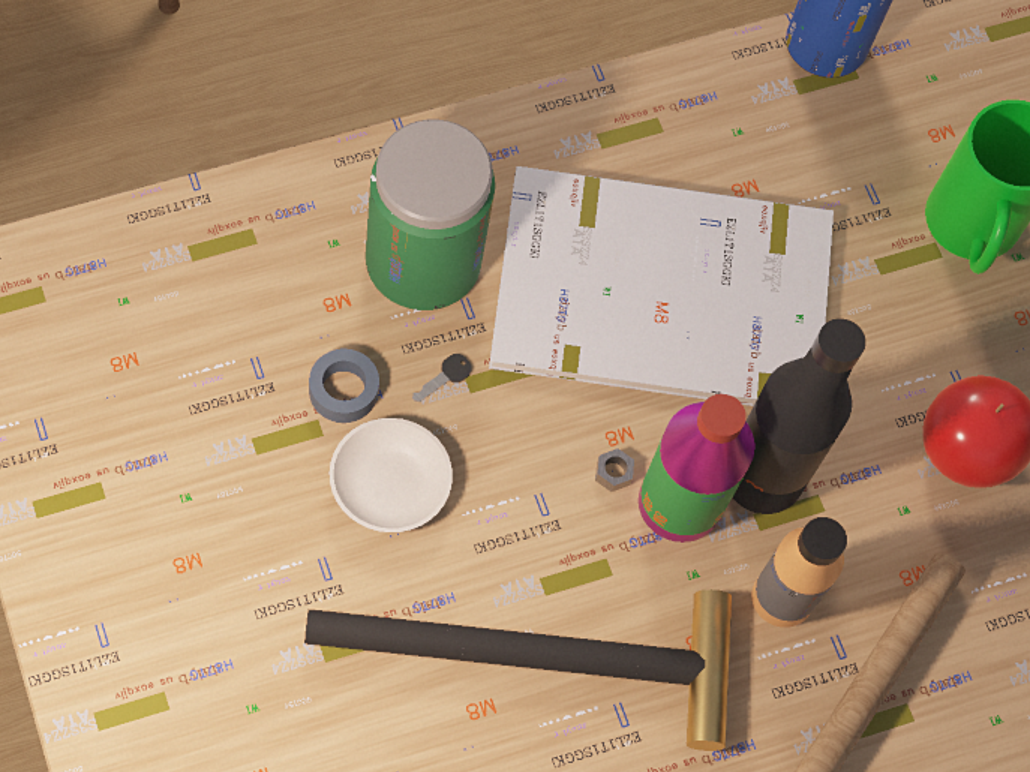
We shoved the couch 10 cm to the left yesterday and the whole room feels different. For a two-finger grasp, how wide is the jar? 8 cm
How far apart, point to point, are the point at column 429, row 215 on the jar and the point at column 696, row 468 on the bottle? 25 cm
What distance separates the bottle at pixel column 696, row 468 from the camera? 139 cm
